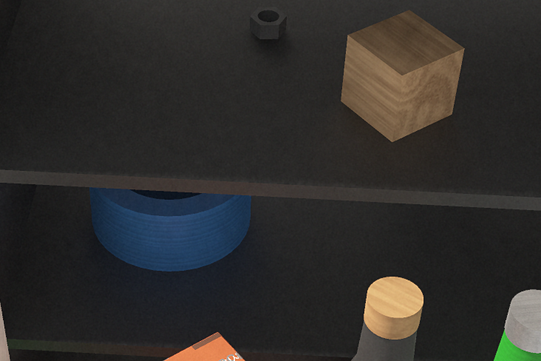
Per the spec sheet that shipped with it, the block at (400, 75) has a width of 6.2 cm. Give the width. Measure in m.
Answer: 0.062m
